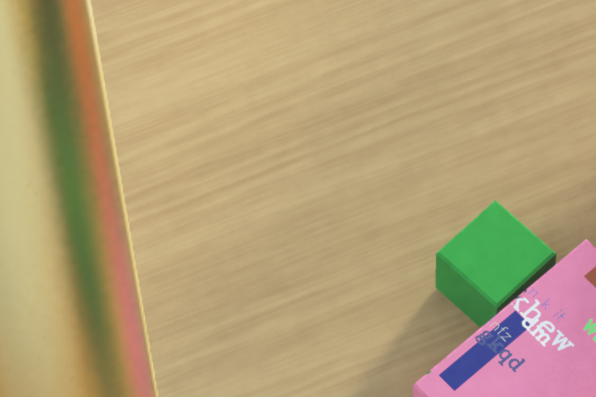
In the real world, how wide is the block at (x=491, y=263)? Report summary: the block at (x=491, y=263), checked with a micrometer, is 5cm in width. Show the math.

Real size = 5.0 cm, as given
Answer: 5.0 cm
